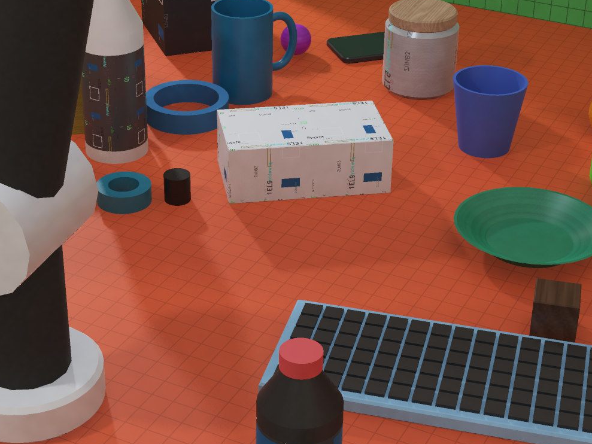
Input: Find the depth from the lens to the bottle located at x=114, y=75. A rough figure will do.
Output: 136 centimetres
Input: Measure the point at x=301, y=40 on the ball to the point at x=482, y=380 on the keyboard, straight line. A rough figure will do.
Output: 71 centimetres
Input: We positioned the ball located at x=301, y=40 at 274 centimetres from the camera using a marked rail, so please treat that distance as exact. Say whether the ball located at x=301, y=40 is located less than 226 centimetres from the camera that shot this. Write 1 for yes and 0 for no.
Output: 0
